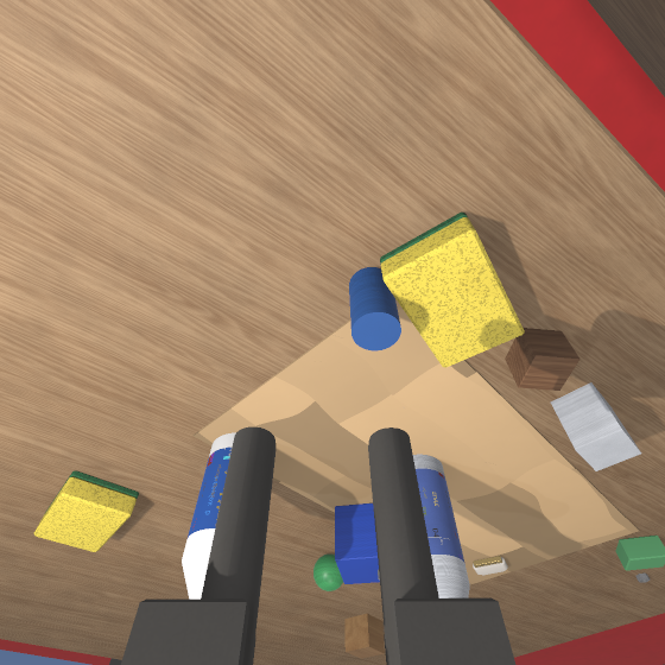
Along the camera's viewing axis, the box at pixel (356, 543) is 16.6 inches out.
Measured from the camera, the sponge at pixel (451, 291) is 9.9 inches away.
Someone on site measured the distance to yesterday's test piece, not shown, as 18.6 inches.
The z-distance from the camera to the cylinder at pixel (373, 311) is 9.2 inches.
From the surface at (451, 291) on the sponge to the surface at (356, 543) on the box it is 11.5 inches.
